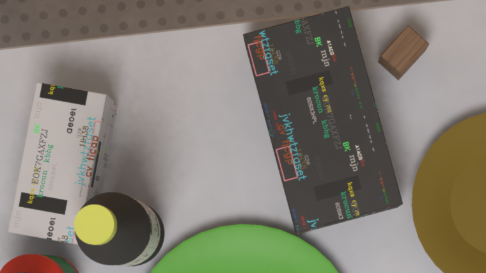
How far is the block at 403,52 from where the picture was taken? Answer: Approximately 120 cm
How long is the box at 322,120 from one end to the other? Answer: Approximately 18.2 cm
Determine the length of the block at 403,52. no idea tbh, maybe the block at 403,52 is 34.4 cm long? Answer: Approximately 4.3 cm
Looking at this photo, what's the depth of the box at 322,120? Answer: Approximately 116.8 cm
